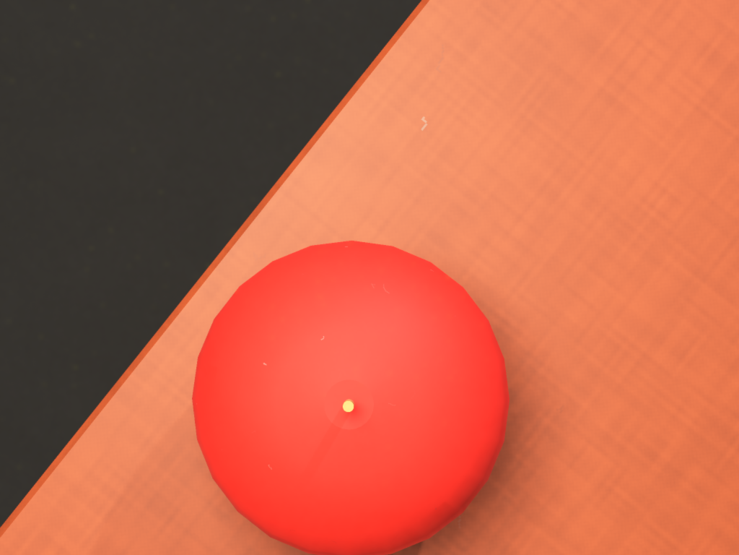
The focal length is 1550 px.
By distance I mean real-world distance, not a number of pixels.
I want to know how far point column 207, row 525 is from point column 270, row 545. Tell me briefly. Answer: Around 1.9 cm.
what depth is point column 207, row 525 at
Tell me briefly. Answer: Around 43.8 cm.
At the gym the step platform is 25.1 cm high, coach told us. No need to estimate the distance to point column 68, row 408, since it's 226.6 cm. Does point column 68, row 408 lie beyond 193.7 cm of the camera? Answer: Yep
